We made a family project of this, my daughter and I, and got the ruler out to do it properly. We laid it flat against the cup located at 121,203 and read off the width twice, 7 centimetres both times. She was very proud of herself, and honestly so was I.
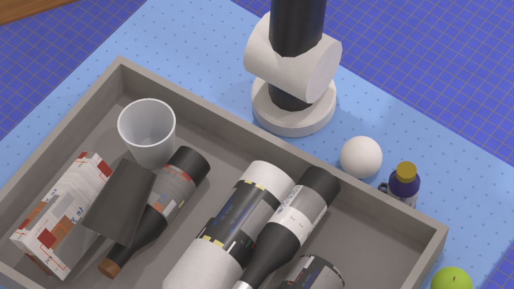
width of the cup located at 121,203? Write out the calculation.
Actual span ≈ 7.0 cm (as stated)
Answer: 7.0 cm
